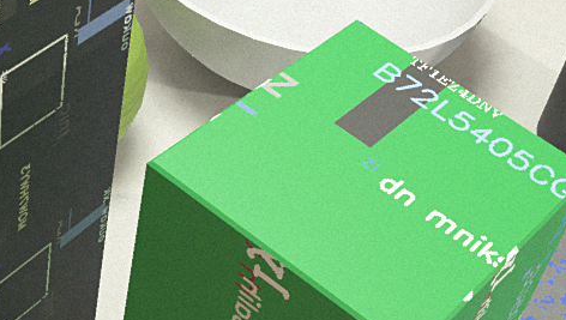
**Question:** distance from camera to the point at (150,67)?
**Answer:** 56.2 centimeters

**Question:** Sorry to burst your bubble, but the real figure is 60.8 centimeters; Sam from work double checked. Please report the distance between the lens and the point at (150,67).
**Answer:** 60.8 centimeters

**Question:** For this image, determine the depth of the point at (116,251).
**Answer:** 52.5 centimeters

